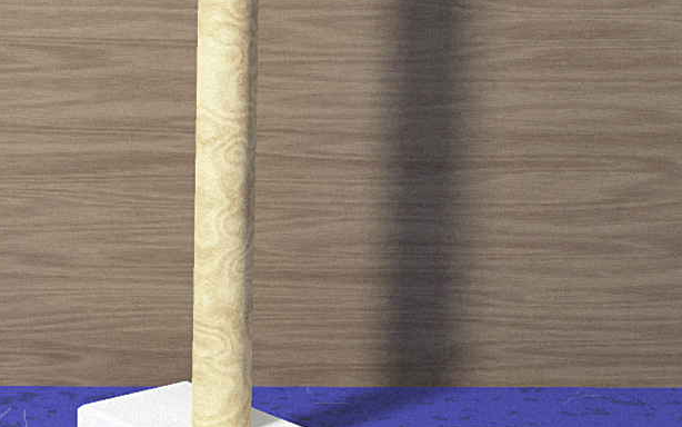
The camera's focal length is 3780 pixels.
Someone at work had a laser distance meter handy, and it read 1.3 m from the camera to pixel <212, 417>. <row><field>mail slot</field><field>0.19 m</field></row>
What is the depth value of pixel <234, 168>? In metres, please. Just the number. 1.28
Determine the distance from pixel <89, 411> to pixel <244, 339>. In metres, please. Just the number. 0.07
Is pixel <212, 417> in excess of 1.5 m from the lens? No.
